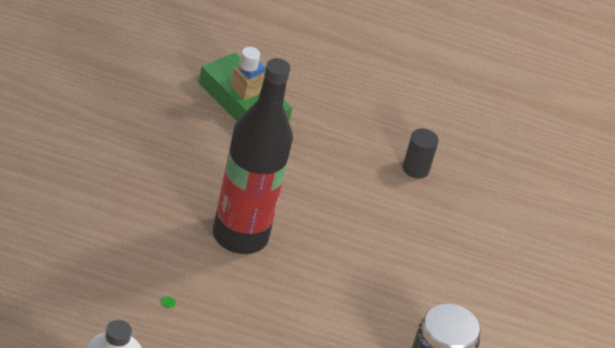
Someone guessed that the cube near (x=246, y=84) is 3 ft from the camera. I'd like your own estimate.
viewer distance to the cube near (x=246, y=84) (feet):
10
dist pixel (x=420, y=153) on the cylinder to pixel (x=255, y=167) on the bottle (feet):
1
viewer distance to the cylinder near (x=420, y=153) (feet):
10
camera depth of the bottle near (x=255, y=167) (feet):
9
